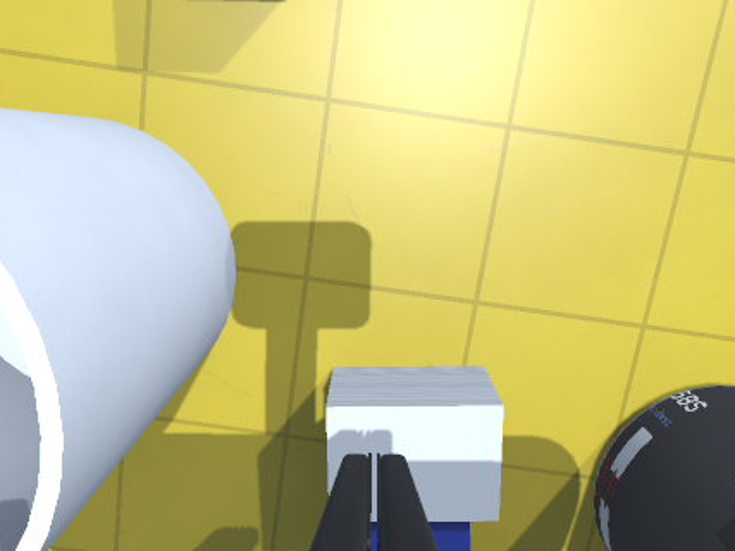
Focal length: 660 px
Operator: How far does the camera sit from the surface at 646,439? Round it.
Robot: 19 cm
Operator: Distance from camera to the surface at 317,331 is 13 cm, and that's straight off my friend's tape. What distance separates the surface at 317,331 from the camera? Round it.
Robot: 13 cm
